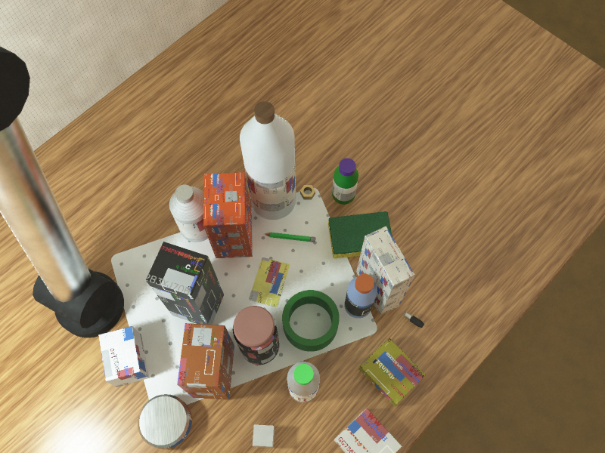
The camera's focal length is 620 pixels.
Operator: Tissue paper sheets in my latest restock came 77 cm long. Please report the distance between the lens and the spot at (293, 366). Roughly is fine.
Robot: 99 cm.
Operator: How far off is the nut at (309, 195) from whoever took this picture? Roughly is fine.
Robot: 120 cm.
